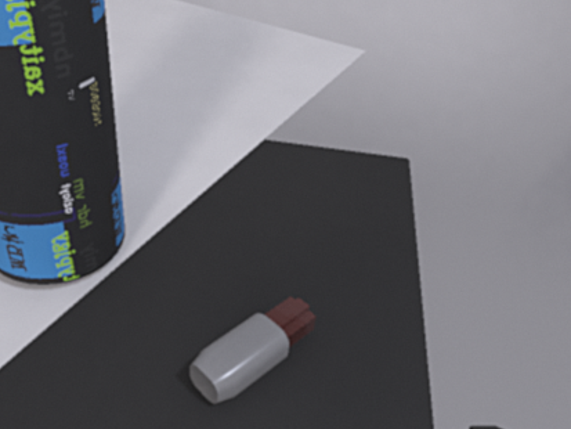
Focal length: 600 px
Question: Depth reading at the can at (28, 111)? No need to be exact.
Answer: about 16 cm

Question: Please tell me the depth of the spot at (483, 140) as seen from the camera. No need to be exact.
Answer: about 205 cm

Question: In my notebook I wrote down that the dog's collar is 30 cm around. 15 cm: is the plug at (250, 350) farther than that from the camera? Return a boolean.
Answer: true

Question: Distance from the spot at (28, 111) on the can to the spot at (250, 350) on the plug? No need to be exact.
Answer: about 10 cm

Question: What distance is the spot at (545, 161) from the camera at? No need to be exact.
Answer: about 198 cm

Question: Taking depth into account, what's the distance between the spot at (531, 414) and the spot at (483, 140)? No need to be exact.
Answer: about 106 cm

